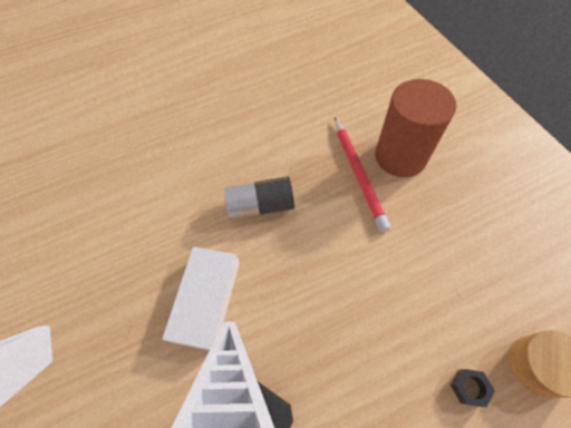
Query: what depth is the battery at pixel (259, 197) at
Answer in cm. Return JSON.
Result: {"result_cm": 25.7}
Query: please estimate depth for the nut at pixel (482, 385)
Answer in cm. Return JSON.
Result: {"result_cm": 21.2}
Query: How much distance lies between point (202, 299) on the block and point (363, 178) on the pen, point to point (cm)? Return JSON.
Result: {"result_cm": 15.1}
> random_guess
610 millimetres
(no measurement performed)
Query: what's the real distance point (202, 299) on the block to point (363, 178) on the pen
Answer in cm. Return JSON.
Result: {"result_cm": 15.1}
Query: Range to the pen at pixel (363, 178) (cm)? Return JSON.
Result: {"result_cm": 27.9}
